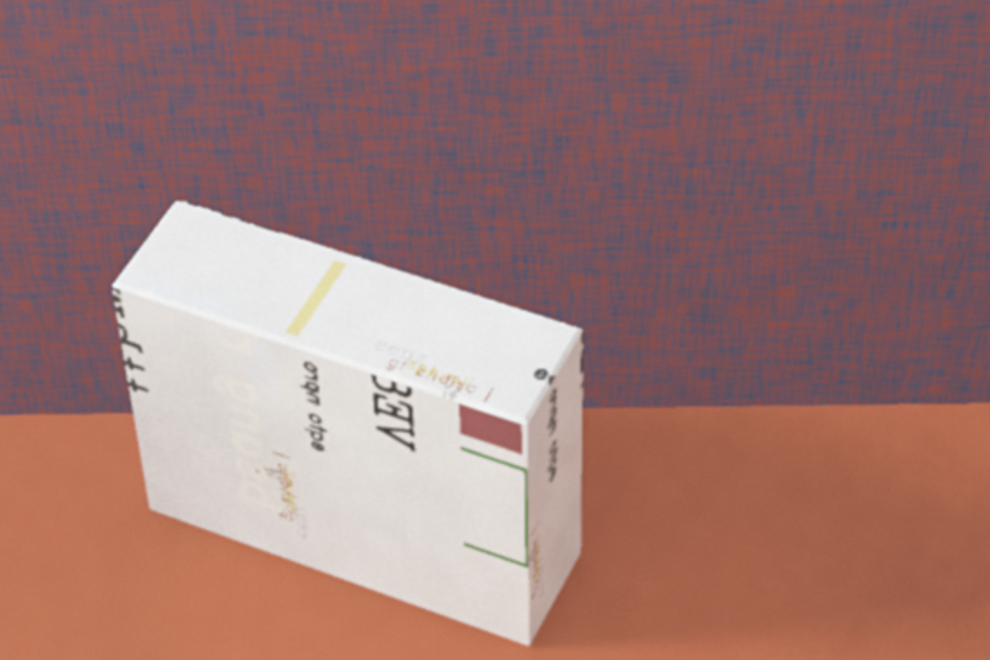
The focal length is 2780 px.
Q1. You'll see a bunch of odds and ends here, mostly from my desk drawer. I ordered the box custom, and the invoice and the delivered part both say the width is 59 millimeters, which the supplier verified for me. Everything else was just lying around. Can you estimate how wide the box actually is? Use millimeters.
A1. 59 millimeters

